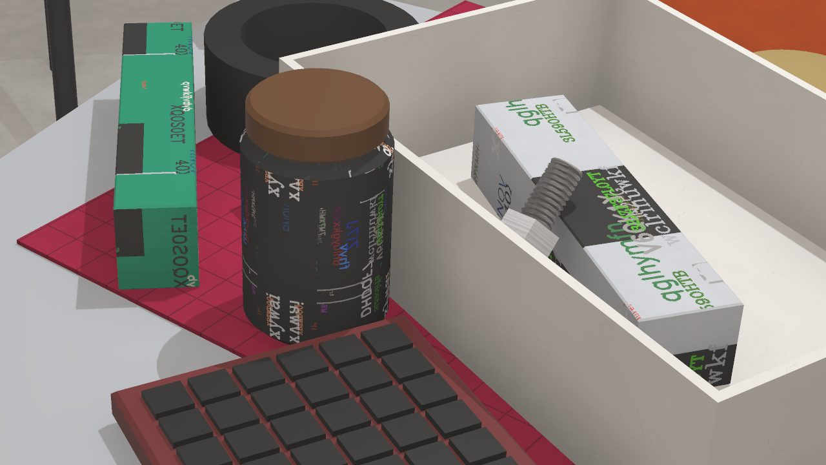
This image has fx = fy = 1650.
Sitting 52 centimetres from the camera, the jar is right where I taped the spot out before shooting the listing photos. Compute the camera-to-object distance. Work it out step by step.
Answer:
Depth ≈ 52.0 cm, as given
There's nothing to calculate: the depth is 52.0 cm.
